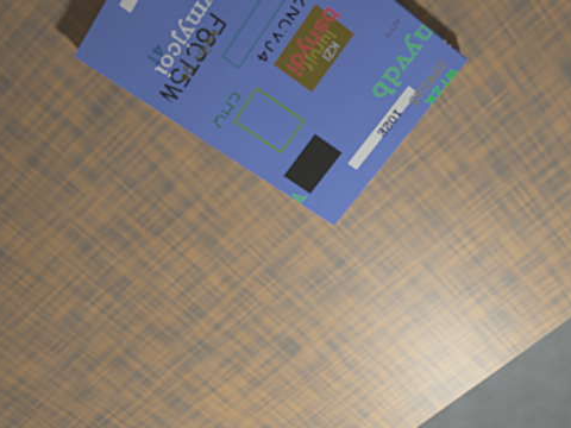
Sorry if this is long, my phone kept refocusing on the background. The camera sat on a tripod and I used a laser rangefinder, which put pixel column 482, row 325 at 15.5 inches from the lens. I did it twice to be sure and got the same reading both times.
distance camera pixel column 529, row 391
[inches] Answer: 43.9
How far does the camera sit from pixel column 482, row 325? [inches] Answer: 15.5
